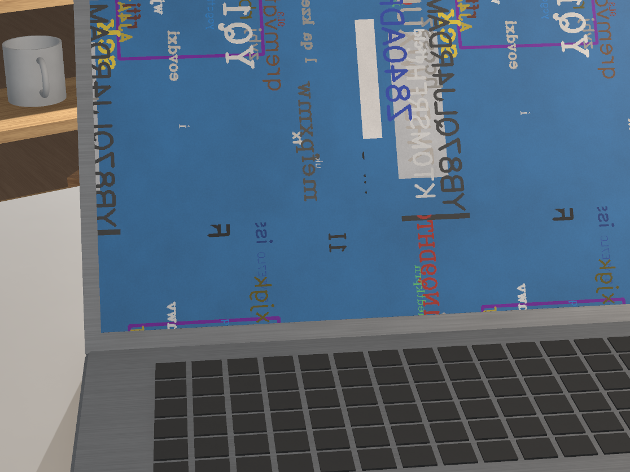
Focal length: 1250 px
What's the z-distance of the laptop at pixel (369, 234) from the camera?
~27.6 inches

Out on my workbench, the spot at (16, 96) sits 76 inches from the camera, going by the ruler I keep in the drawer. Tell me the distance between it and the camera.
76 inches

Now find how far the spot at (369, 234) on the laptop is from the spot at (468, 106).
~3.8 inches

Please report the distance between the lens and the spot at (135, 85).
~27.9 inches

